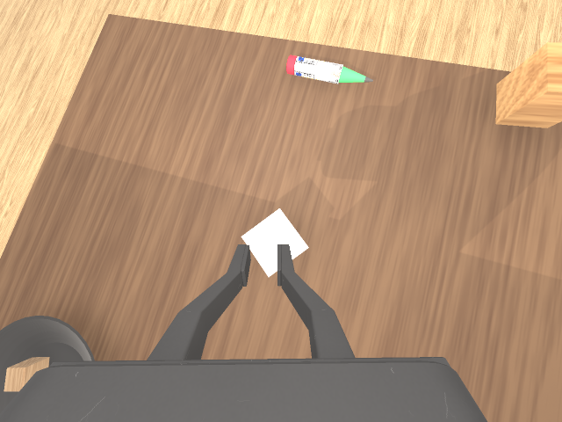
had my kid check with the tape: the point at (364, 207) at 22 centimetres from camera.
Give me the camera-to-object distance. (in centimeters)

22 cm

